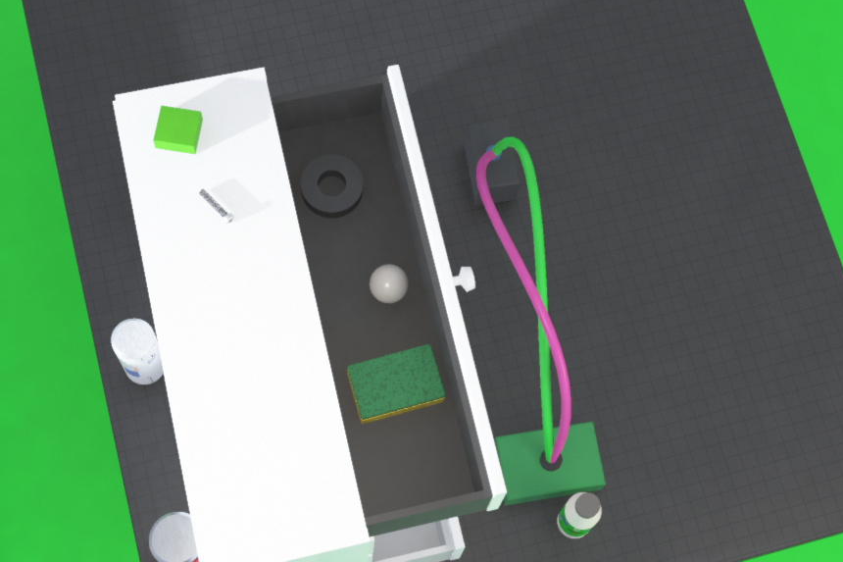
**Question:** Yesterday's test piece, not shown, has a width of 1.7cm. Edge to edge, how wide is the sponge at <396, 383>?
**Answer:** approximately 7cm

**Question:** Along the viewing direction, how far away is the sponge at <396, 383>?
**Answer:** approximately 166cm

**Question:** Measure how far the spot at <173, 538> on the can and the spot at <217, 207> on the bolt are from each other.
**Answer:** approximately 47cm

